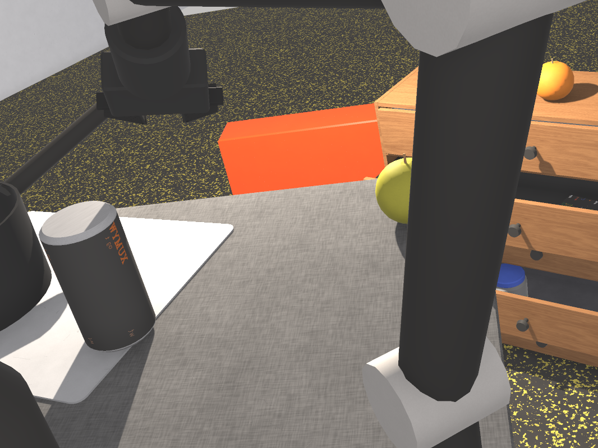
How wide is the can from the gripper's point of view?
6.4 centimeters

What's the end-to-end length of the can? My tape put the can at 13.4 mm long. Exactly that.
About 13.4 centimeters, going by the photo. Is 13.4 mm a typo?

